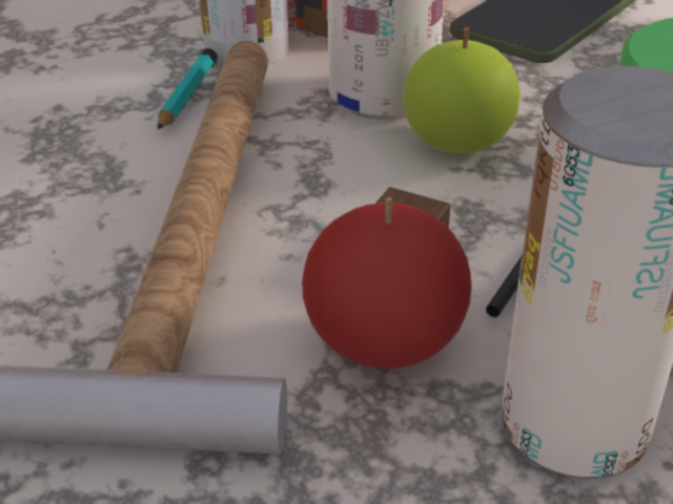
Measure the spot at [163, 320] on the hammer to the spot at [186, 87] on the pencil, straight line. about 22.1 cm
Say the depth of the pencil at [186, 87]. about 54.1 cm
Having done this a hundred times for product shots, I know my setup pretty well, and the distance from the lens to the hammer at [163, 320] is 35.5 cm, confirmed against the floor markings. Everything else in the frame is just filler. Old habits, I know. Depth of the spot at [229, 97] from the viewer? about 49.4 cm
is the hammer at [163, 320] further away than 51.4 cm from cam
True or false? false
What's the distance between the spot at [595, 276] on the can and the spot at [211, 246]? about 19 cm
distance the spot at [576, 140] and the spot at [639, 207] about 2.5 cm
